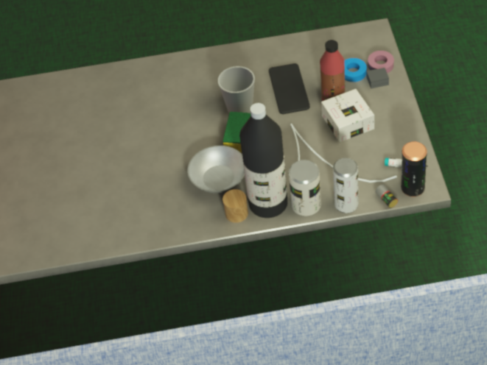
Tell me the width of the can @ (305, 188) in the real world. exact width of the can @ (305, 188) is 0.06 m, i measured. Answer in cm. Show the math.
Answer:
Real size = 6.0 cm, as given
No estimate is needed, so the answer is 6.0 cm.
